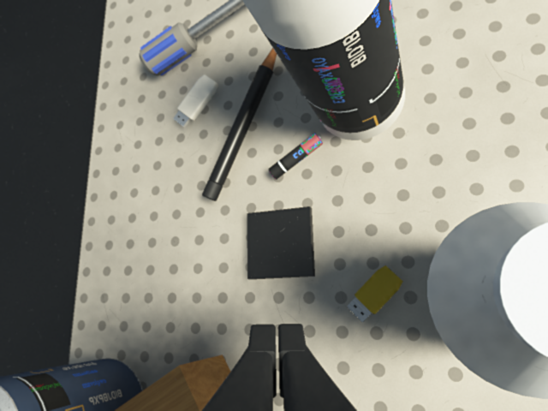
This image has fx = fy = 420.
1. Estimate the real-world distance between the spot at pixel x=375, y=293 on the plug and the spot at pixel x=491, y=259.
159 mm
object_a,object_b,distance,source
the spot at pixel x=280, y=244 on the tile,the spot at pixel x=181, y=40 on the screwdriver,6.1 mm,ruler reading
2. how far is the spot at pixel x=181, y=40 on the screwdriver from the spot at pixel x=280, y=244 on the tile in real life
Roughly 193 mm. The 6.1 mm figure must have the wrong number or unit.
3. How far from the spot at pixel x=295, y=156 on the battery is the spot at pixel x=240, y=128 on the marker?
53 mm
